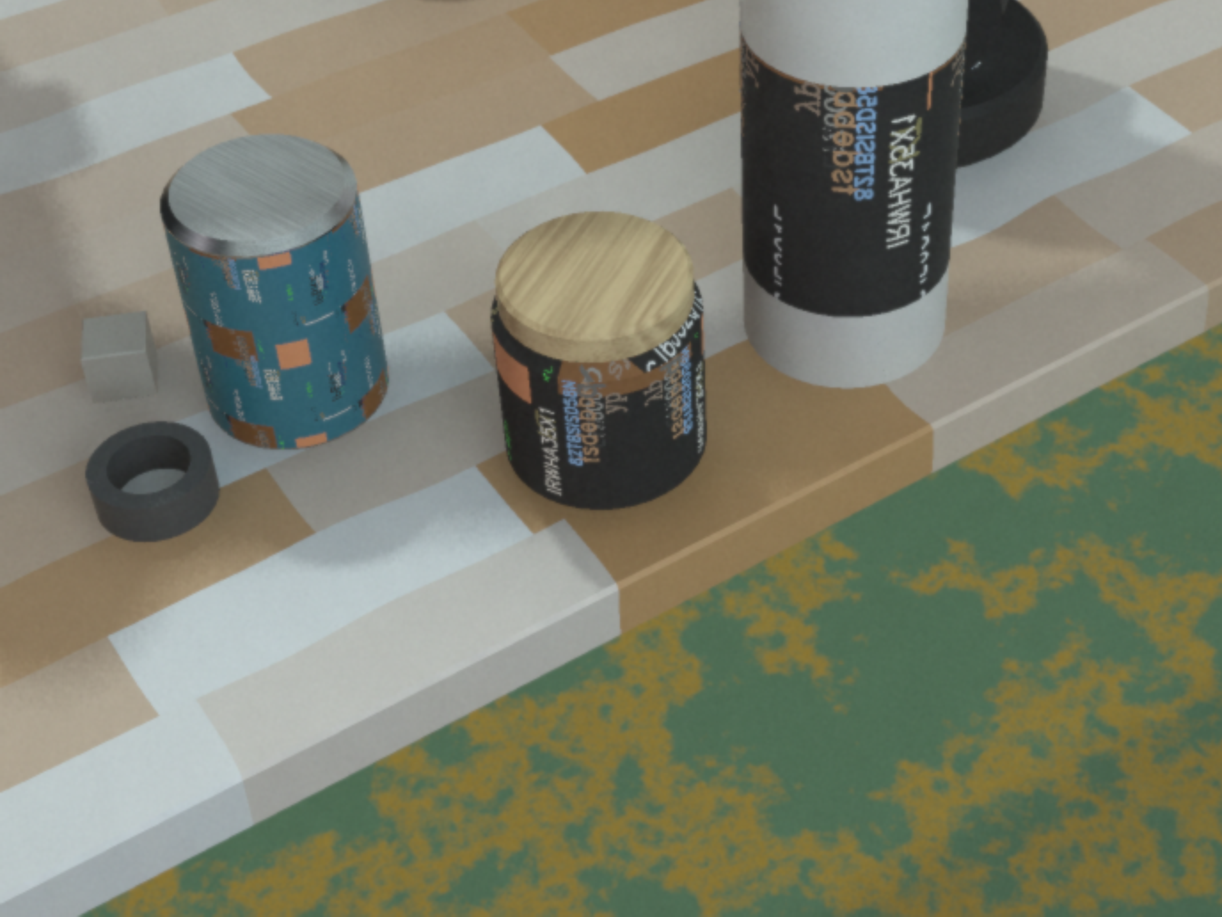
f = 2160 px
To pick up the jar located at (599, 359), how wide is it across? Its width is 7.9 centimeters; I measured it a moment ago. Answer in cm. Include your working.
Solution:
Real size = 7.9 cm (given)
So the width is 7.9 cm.
